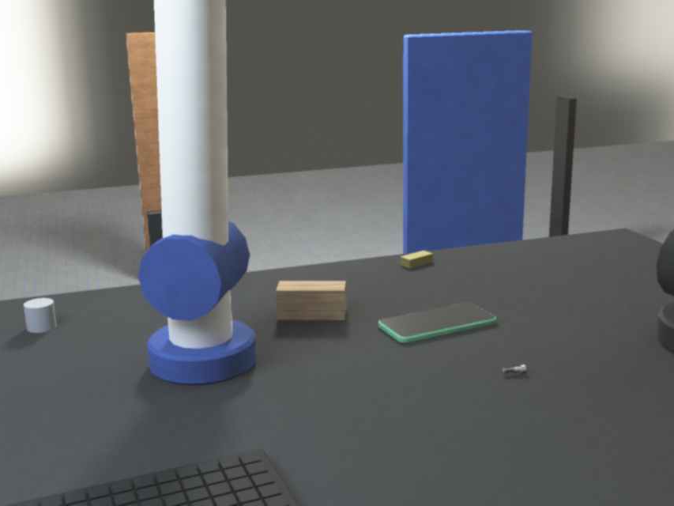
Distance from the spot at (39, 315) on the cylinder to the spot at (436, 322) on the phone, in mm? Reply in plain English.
approx 511 mm
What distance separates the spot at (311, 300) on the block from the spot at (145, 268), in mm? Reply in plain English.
Roughly 266 mm.
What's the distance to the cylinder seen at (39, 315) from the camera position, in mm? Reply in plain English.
It's roughly 1096 mm from the lens.
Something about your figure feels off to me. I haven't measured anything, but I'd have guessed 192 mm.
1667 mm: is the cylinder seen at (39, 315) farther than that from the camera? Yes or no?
No.
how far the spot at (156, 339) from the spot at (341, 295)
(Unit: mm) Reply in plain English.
My estimate is 256 mm.
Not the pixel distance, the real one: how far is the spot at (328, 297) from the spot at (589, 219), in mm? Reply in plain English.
About 3574 mm, straight-line.
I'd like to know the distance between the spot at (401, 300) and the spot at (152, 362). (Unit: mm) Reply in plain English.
About 380 mm apart.
